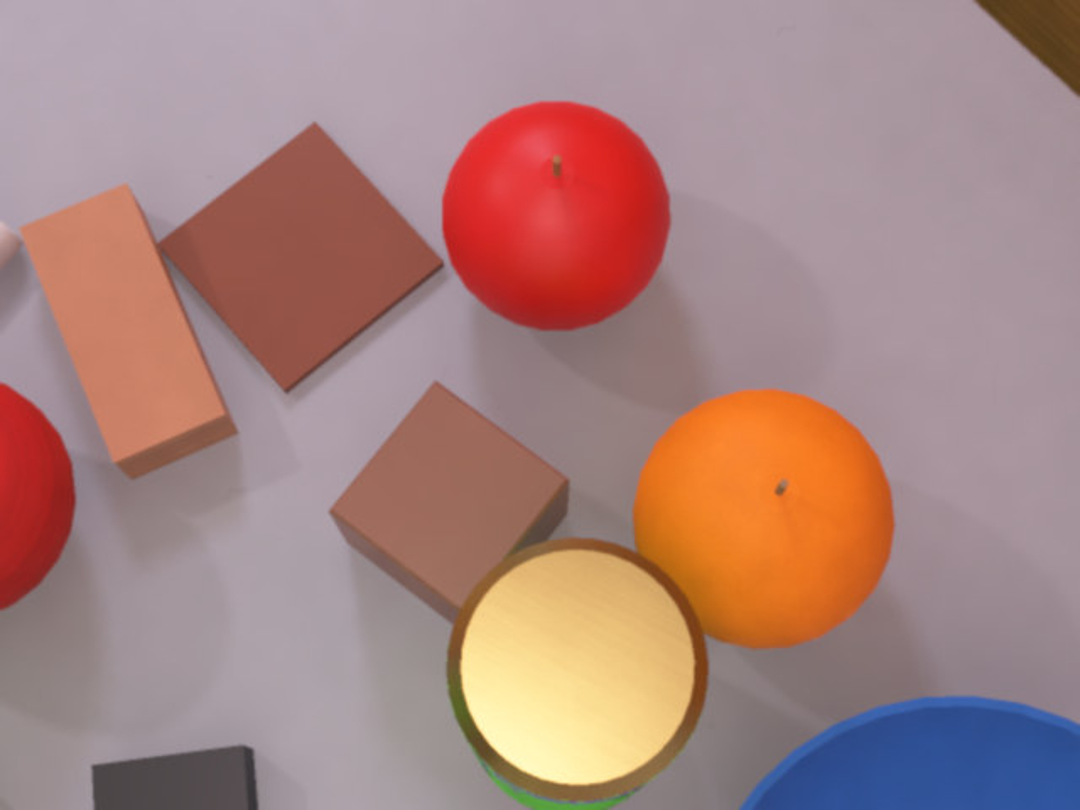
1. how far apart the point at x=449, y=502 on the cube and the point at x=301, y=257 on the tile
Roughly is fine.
0.12 metres
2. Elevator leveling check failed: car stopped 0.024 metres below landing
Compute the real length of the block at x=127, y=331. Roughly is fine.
0.09 metres
